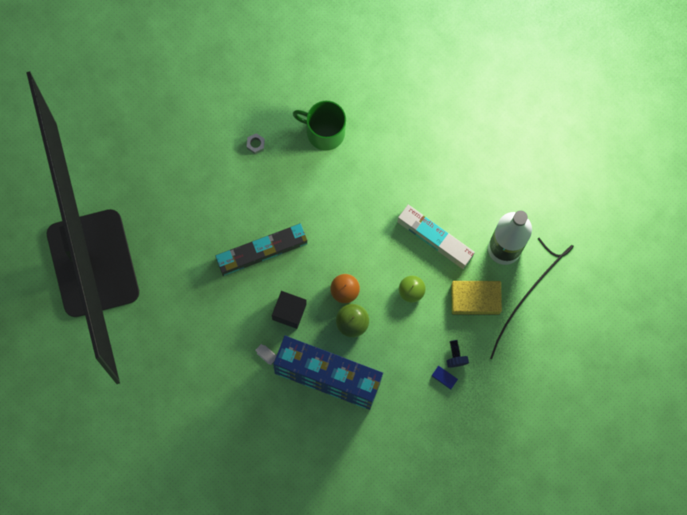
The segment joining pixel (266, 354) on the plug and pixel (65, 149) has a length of 0.7 m.
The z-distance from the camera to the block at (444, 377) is 3.8 m.
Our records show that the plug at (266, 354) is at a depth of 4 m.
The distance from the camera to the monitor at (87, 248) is 4 m.
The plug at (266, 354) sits 4 m from the camera.
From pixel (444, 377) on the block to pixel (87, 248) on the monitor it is 0.9 m.
